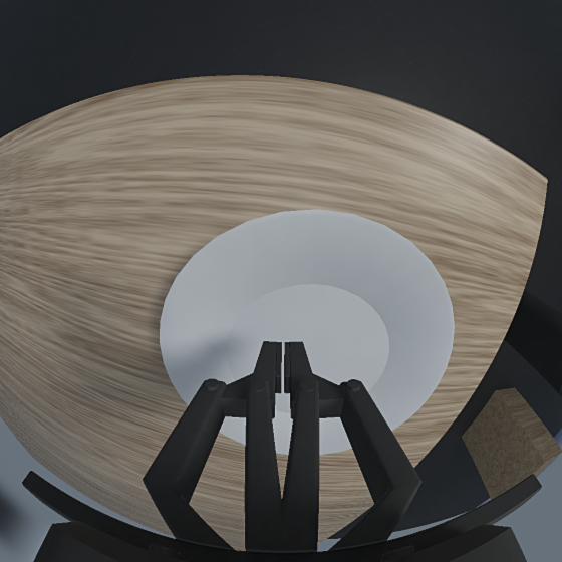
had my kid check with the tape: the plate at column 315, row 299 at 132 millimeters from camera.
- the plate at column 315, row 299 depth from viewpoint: 132 millimeters.
